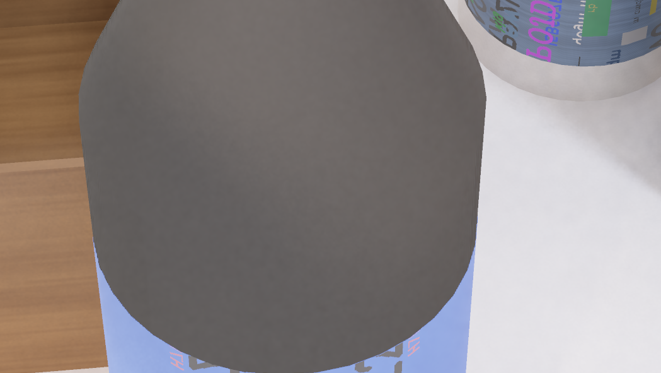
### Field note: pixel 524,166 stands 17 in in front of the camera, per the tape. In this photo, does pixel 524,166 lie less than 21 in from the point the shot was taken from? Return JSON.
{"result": true}

